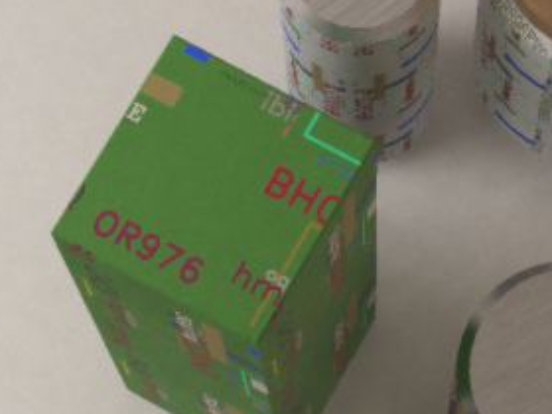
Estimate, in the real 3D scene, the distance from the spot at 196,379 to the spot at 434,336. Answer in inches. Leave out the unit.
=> 5.2
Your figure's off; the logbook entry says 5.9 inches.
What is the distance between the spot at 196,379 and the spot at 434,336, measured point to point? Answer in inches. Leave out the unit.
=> 5.9
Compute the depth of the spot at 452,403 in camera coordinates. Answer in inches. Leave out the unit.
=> 33.3
